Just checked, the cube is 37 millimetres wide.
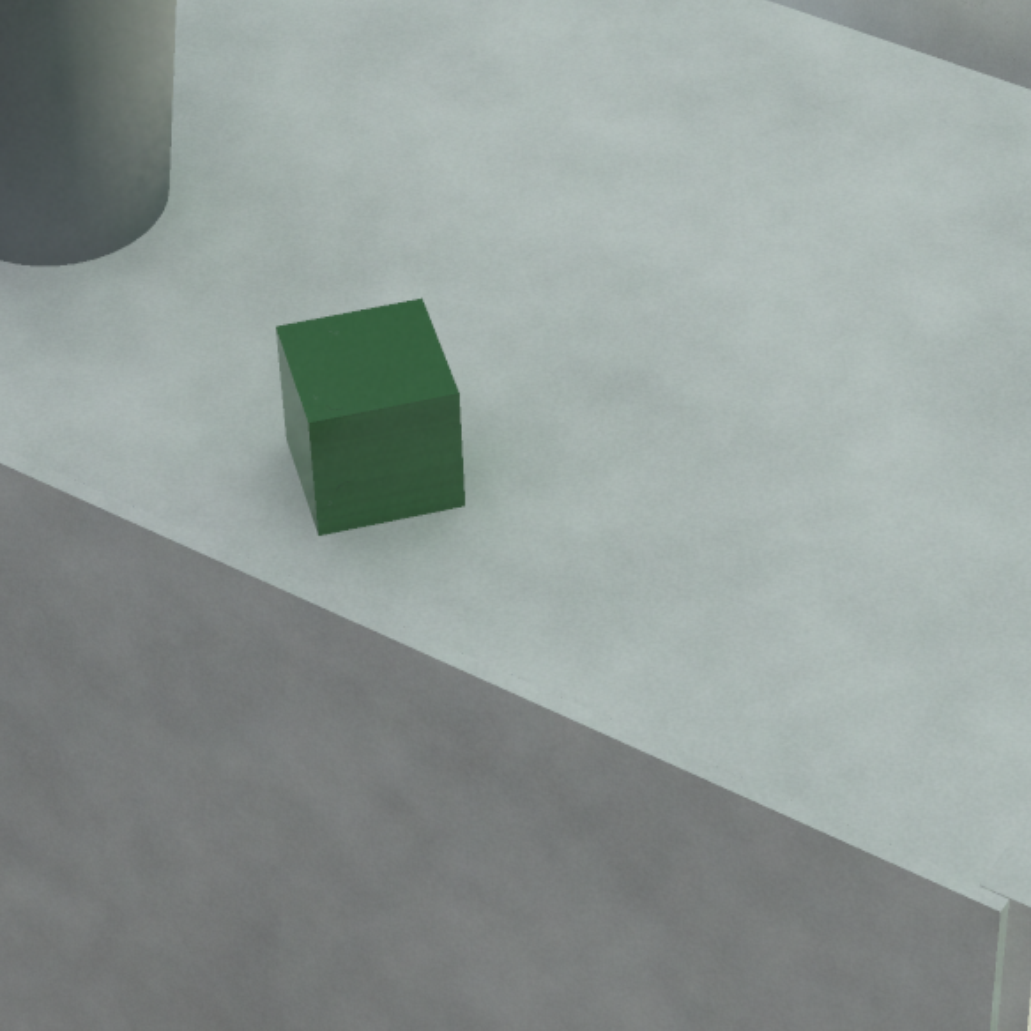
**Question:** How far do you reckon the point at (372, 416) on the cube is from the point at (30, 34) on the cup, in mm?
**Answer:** 115

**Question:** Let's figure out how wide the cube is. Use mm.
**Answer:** 37

